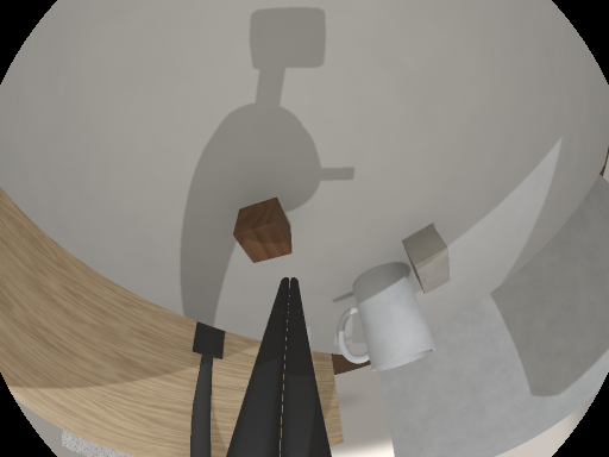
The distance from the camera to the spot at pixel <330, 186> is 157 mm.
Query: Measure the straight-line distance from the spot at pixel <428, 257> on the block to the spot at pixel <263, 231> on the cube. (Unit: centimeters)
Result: Approximately 15.3 cm
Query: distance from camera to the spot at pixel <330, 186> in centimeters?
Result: 15.7 cm
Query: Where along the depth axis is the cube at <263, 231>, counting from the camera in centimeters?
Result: Approximately 13.8 cm
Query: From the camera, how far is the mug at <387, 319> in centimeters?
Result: Approximately 18.5 cm
